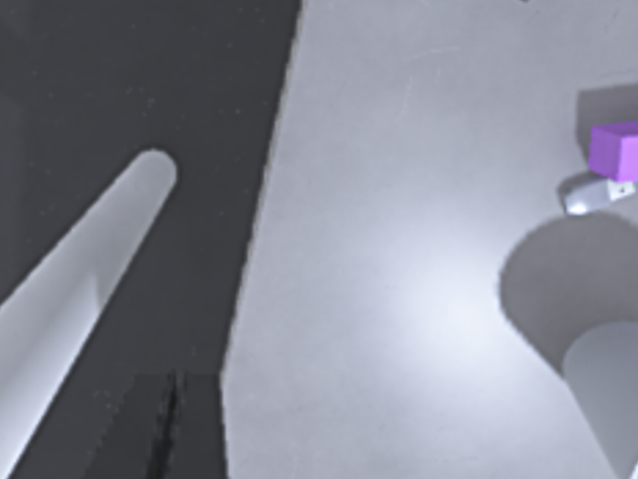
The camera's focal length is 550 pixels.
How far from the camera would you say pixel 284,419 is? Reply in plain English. It's 36 cm away.
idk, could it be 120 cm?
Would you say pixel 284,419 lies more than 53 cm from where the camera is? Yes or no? No.
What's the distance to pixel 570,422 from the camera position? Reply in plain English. I'd say 37 cm.
